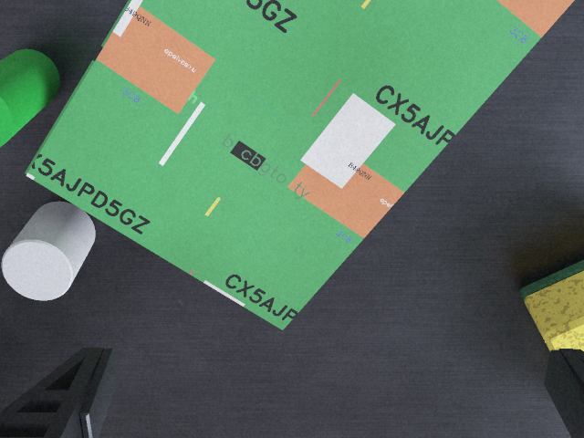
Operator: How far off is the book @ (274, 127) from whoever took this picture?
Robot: about 255 millimetres
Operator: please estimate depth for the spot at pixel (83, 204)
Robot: about 270 millimetres
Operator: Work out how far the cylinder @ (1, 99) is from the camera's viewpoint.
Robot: about 223 millimetres
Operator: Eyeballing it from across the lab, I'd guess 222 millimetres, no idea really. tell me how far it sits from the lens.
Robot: about 223 millimetres
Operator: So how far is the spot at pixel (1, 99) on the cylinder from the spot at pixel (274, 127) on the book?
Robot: about 93 millimetres
